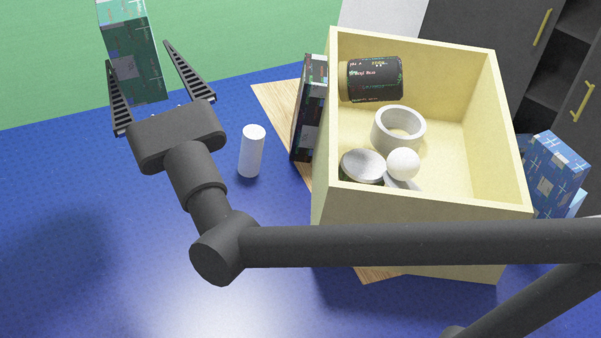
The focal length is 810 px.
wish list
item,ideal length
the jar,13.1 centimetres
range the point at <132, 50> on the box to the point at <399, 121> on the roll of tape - 62.2 centimetres
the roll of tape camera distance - 150.7 centimetres
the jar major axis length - 10.5 centimetres
